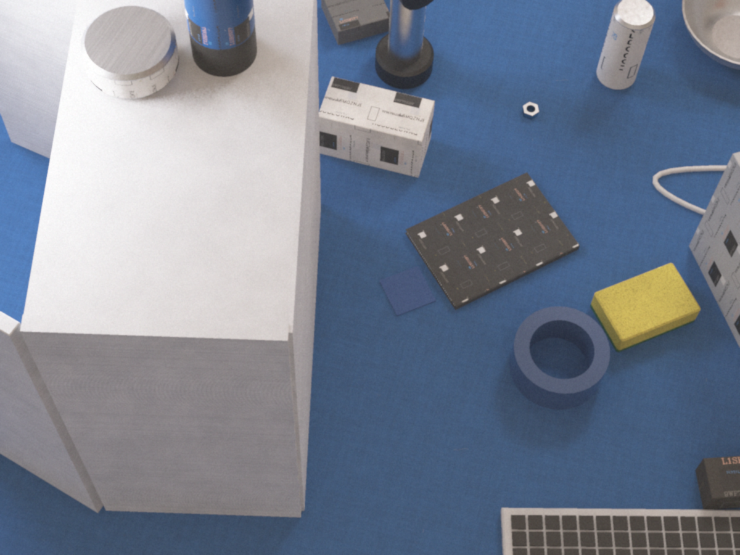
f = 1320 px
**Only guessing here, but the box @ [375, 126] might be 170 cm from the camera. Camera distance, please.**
Its depth is about 163.5 cm.

